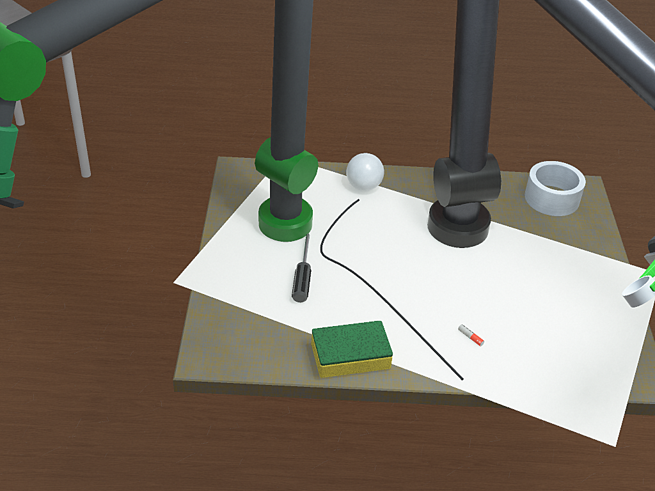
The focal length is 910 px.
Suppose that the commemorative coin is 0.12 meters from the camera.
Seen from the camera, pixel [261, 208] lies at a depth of 1.51 meters.
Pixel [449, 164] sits 1.44 meters from the camera.
